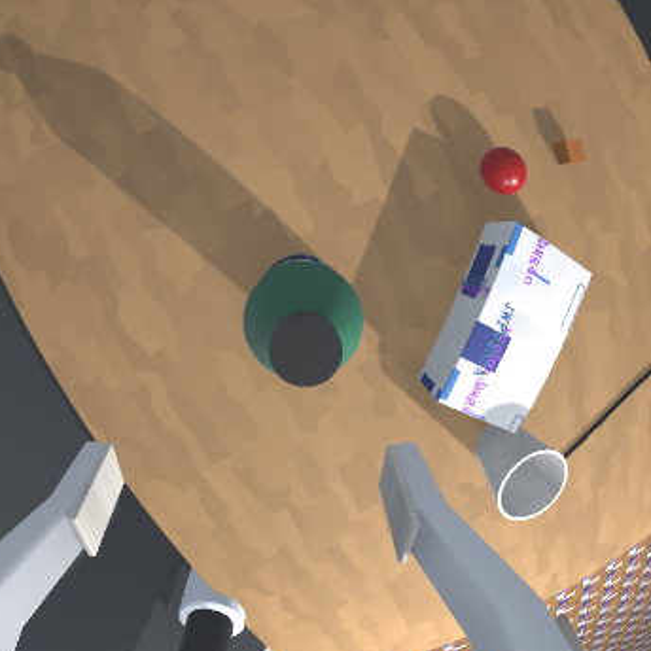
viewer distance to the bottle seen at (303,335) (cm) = 16.1
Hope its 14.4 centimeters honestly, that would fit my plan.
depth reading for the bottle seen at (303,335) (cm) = 16.1
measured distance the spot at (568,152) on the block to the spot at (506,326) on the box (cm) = 18.5
